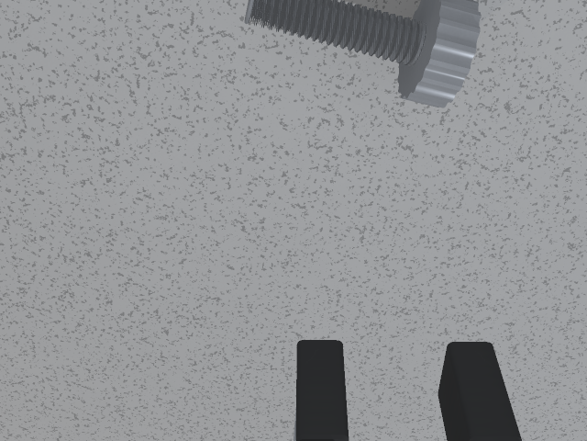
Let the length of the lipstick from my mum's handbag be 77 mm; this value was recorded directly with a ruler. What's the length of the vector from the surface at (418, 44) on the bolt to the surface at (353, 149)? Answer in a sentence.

The surface at (418, 44) on the bolt and the surface at (353, 149) are 64 mm apart.

